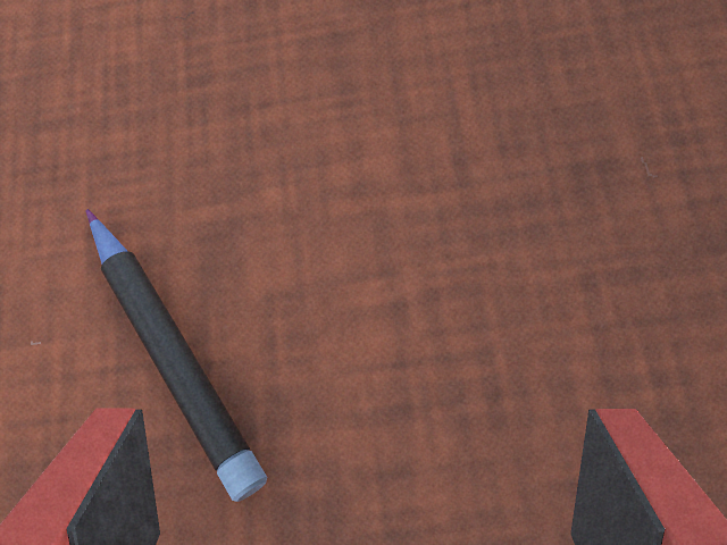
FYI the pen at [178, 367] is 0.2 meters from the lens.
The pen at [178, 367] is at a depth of 0.2 meters.
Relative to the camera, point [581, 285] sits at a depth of 0.2 meters.
